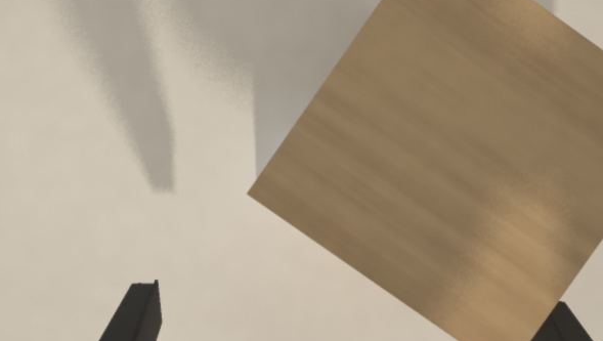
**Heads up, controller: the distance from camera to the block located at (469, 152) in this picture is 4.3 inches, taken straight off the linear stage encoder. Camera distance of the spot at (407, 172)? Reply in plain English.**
4.3 inches from the camera.

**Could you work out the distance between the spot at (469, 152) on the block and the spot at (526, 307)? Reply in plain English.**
I get 1.2 inches.

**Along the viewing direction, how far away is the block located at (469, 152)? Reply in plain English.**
That's given as 4.3 inches.

